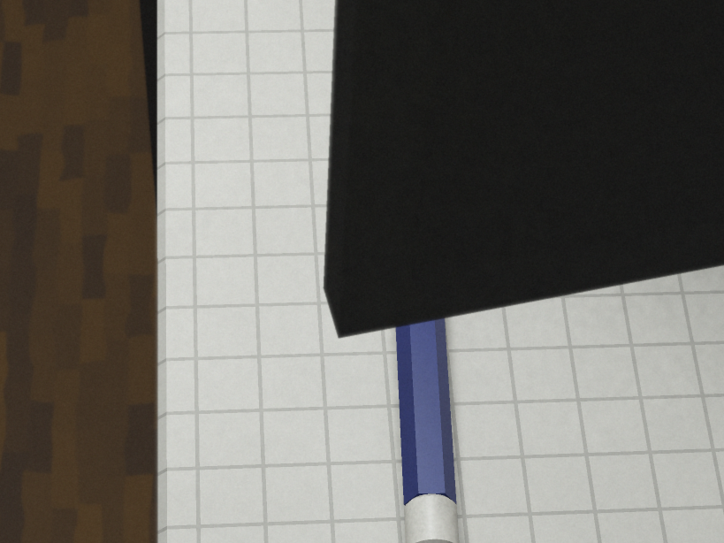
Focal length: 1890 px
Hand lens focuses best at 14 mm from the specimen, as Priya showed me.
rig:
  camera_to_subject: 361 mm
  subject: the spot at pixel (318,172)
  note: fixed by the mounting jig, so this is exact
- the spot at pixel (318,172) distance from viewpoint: 361 mm
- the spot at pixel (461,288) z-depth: 191 mm
